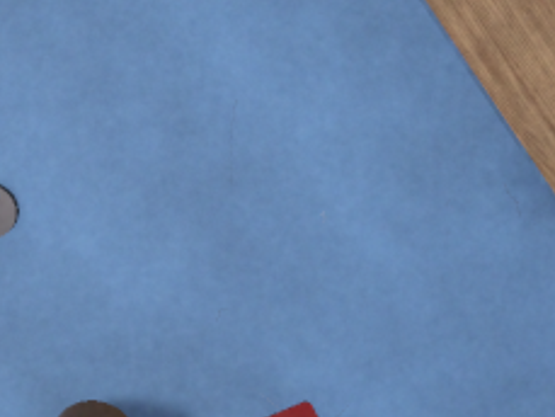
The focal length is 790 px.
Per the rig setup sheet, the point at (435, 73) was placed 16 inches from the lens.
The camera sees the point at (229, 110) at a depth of 16 inches.
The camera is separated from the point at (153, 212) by 17 inches.
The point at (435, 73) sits 16 inches from the camera.
